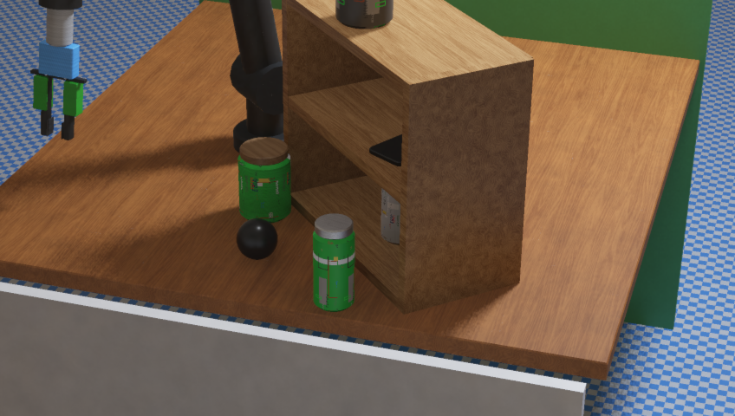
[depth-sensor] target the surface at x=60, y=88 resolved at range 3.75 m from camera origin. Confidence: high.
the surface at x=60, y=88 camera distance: 3.75 m
